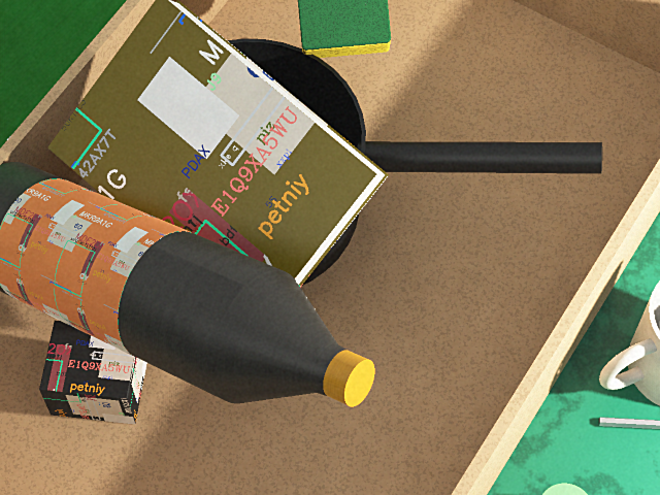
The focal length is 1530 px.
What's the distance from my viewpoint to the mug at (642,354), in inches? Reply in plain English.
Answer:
41.2 in or so.
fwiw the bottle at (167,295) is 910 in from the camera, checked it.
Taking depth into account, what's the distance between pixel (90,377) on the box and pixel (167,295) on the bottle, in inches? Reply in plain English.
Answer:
About 6.1 in, straight-line.
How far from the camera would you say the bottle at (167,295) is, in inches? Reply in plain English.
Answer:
Roughly 36.7 in. The 910 in figure must have the wrong number or unit.
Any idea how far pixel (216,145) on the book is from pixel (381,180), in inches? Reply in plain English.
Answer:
Straight line: 4.4 in.
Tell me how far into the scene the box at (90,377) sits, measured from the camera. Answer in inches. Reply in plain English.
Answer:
It's 41.7 in away.
